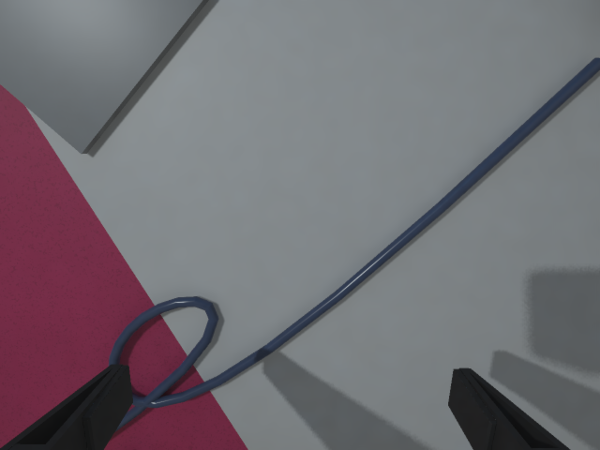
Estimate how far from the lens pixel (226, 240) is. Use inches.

5.3 in.

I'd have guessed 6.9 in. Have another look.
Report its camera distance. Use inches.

5.3 in.

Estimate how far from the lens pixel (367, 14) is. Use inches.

4.5 in.

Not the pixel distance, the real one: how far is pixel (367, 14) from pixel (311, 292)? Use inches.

4.1 in.

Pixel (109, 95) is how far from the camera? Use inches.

4.6 in.

